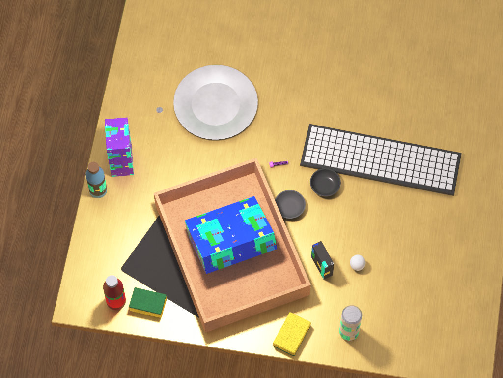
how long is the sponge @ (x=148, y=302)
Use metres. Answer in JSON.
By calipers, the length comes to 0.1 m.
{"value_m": 0.1}
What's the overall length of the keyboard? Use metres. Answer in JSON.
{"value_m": 0.47}
